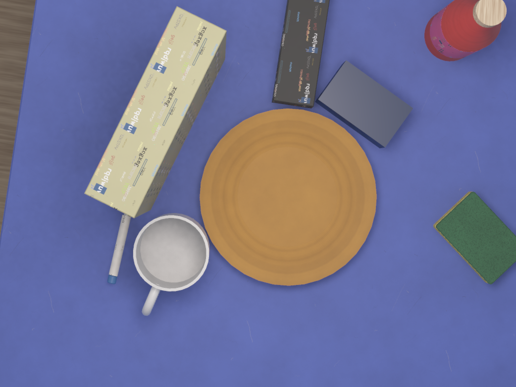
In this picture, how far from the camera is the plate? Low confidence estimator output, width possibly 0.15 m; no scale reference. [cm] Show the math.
Real size: about 20.1 cm
Edges: (225, 134), (350, 259)
Size in the image = sqrt((350 - 225)^2 + (259 - 134)^2) = 177 px
Focal length: about 1320 px
Distance = focal length * real size / size in the image = 1320 * 20.1 / 177 = 149.9 cm
